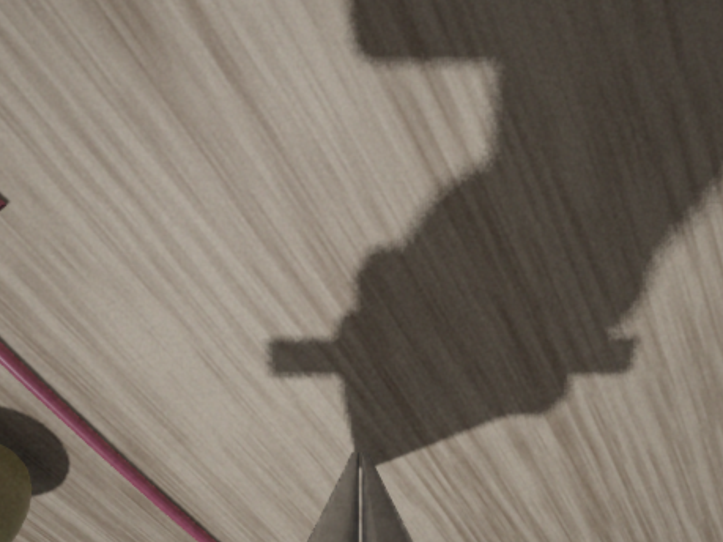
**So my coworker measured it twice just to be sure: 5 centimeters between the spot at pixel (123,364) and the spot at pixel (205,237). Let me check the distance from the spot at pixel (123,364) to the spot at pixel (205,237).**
5 centimeters

